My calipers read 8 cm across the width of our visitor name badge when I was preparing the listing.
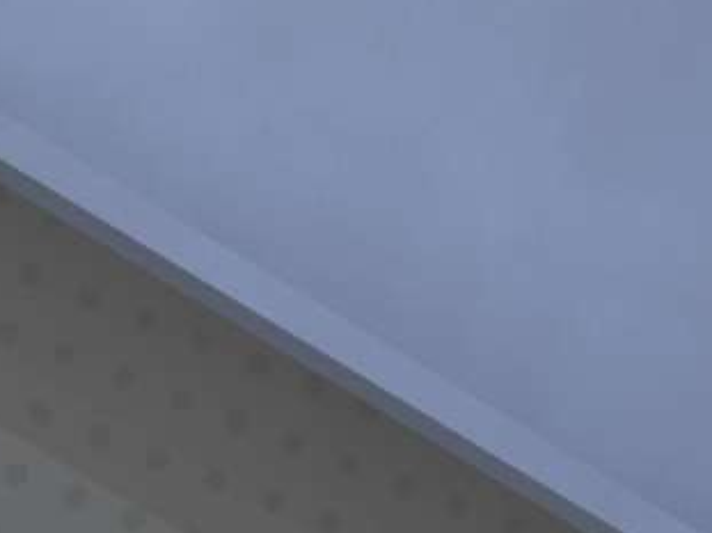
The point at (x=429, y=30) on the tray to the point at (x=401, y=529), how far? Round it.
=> It's about 8 cm.
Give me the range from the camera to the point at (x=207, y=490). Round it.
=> Its depth is about 16 cm.
